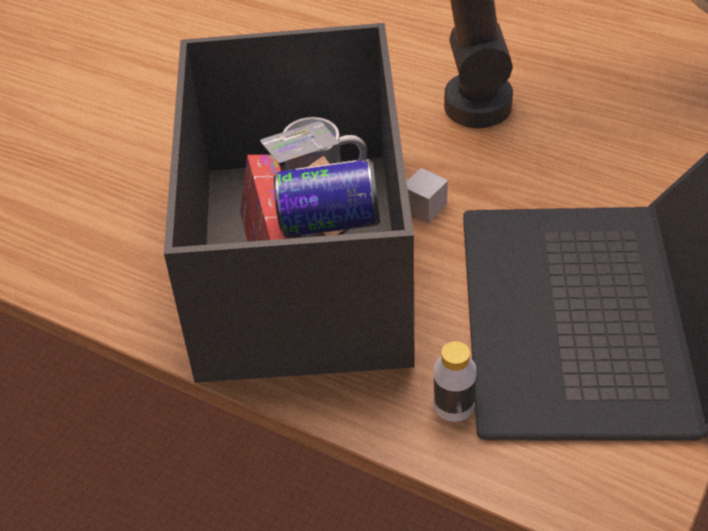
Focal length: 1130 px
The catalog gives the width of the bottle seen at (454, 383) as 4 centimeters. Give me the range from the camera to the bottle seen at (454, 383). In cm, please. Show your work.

True size ≈ 4.0 cm, as given
Endpoints: (434, 380), (475, 382)
Size in pixels = sqrt((475 - 434)^2 + (382 - 380)^2) = 41 px
Distance = focal length * true size / size in pixels = 1130 * 4.0 / 41 = 110.2 cm
